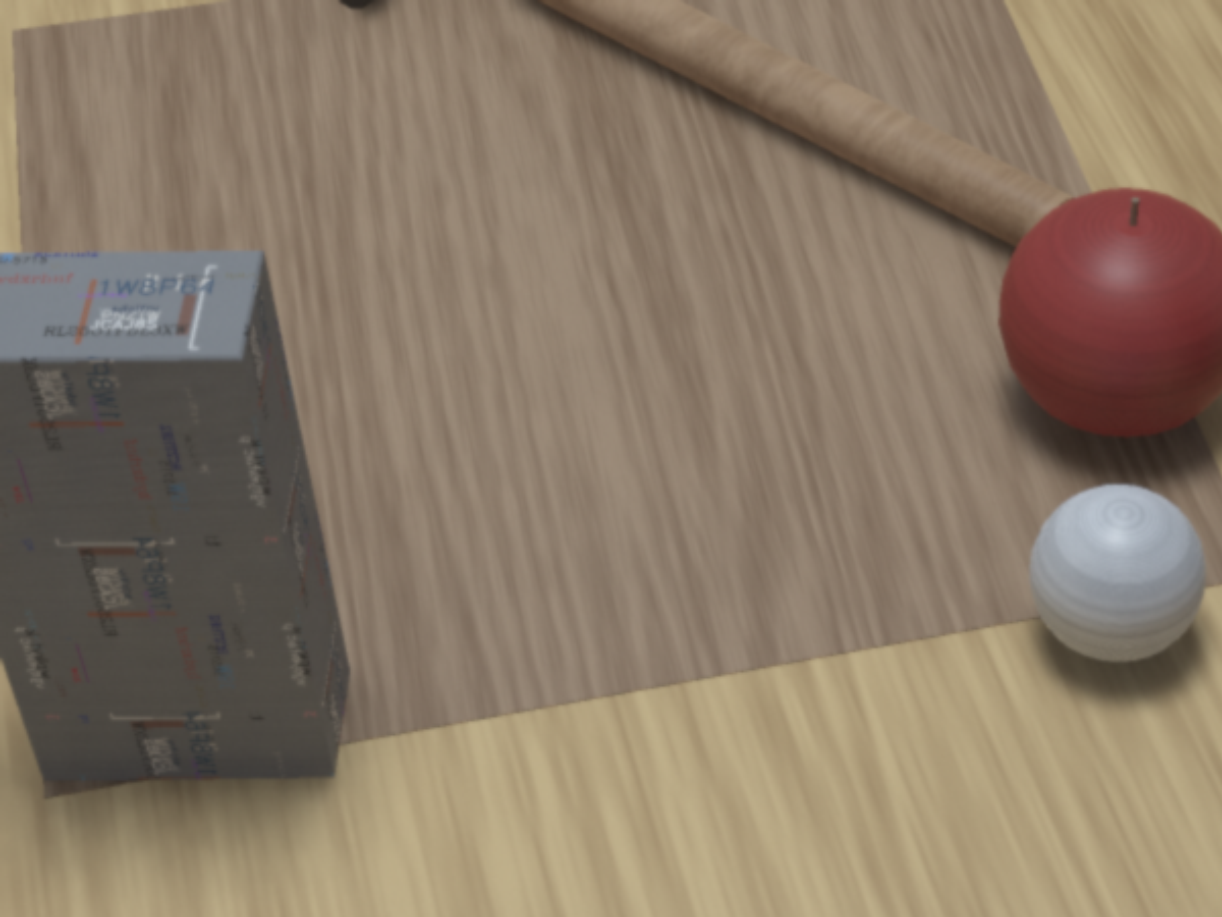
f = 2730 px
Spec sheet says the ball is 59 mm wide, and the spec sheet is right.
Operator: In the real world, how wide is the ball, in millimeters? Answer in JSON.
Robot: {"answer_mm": 59}
